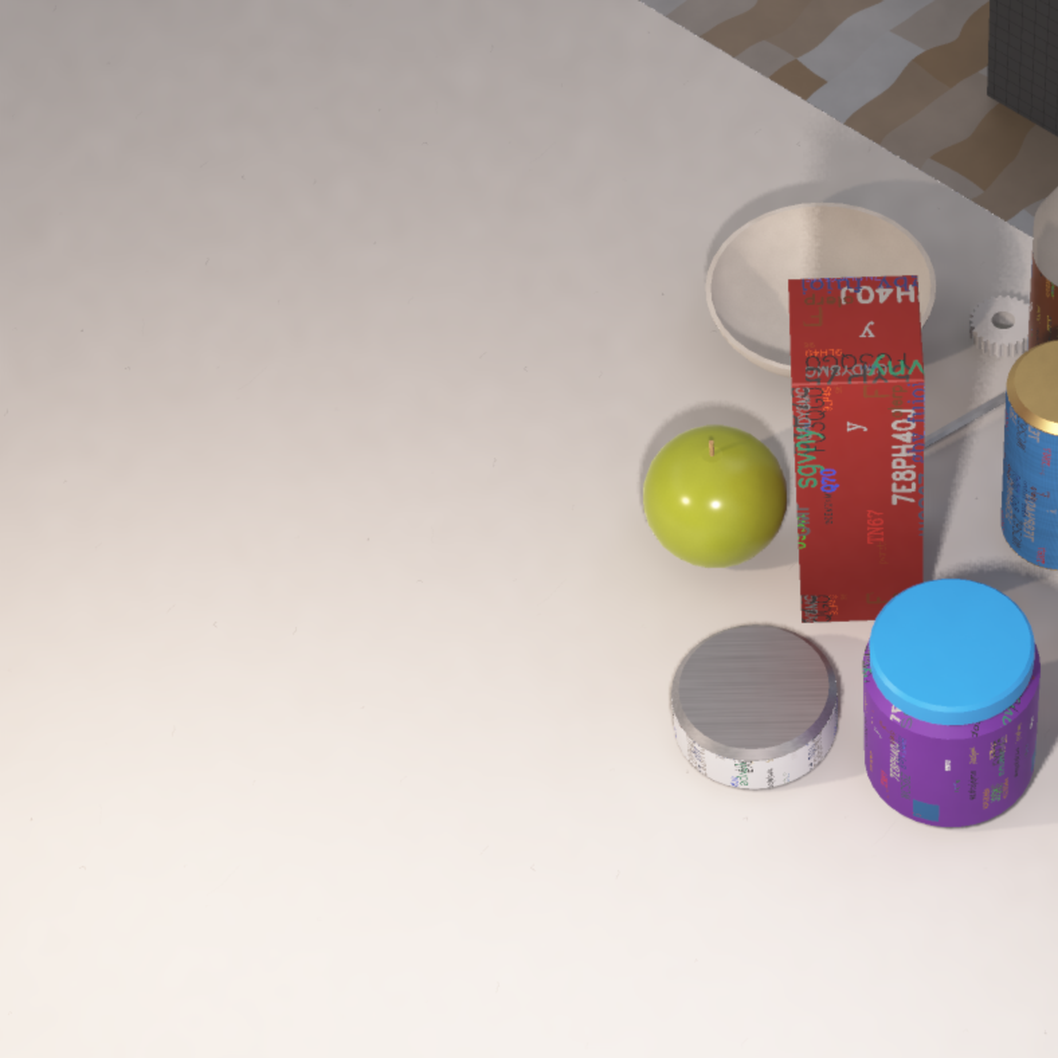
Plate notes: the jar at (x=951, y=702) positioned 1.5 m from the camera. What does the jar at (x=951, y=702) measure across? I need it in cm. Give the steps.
Distance ≈ 150.0 cm, as given
Edge pixels: (863, 702), (1038, 702)
Size in the image = 1038 - 863 = 175 px
Focal length ≈ 3090 px
Real size = distance · size in the image / focal length = 150.0 · 175 / 3090 = 8.5 cm
